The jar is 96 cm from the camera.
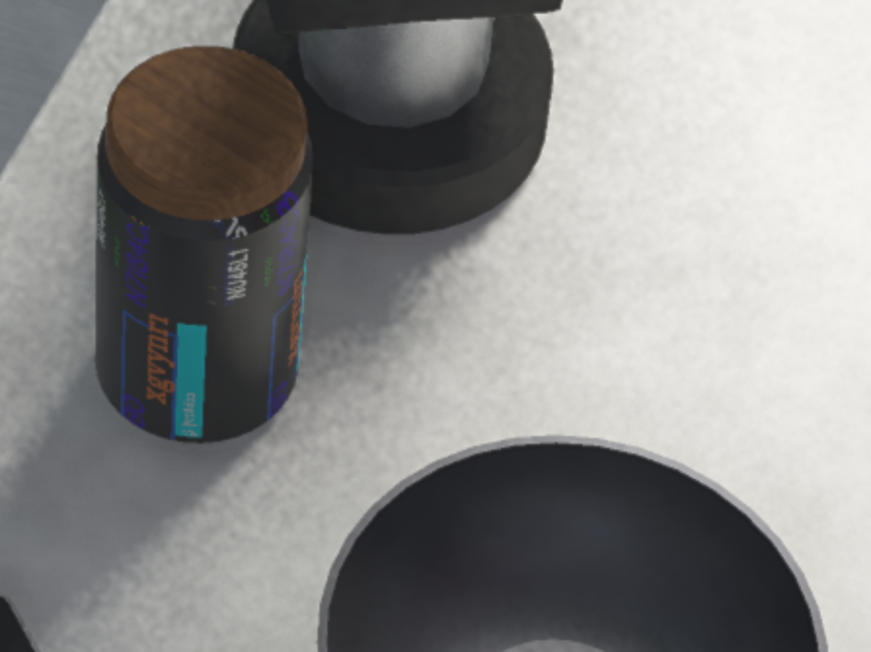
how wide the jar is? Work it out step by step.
Distance ≈ 96.0 cm (as stated)
Edge pixels: (95, 239), (307, 249)
Size in the image = sqrt((307 - 95)^2 + (249 - 239)^2) = 212 px
Focal length ≈ 4010 px
Real size = distance * size in the image / focal length = 96.0 * 212 / 4010 = 5.1 cm
